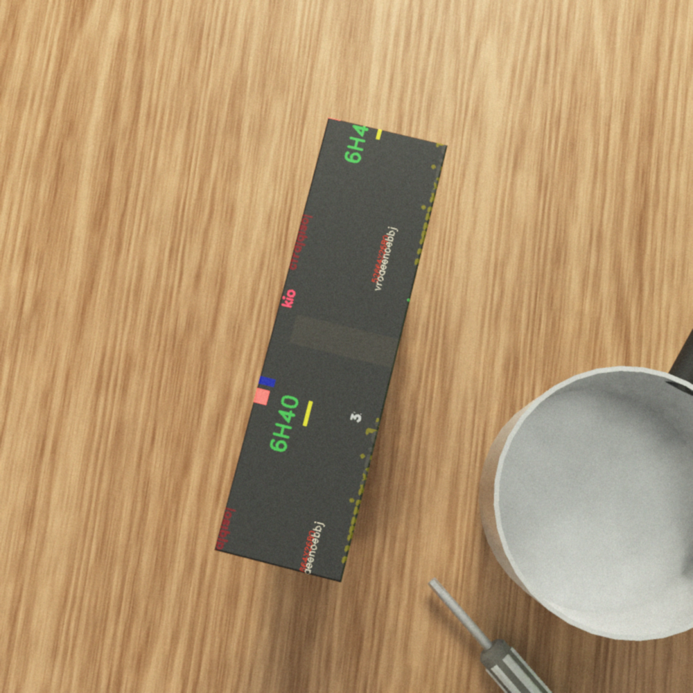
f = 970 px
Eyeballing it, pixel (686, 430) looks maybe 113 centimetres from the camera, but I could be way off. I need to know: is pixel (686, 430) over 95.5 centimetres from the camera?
no
